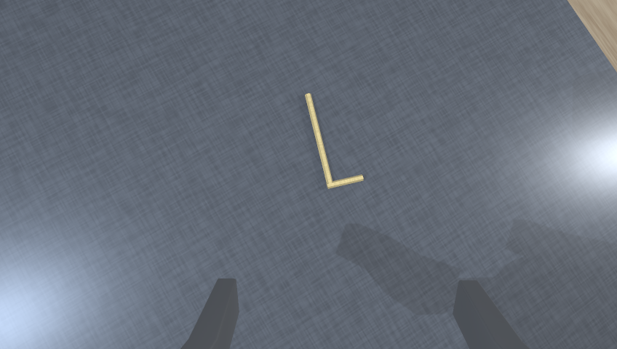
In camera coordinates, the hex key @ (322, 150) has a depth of 21.9 centimeters.
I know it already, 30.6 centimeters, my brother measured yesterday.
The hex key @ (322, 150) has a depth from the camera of 30.6 centimeters.
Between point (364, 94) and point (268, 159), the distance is 10.1 centimeters.
